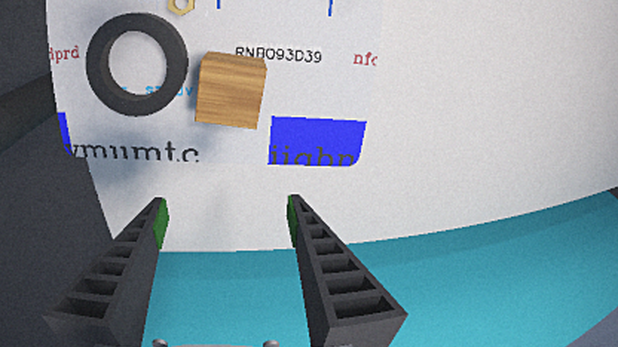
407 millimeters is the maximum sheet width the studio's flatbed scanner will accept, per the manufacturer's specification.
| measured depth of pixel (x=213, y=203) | 401 millimeters. |
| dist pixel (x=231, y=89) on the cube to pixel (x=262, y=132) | 97 millimeters. |
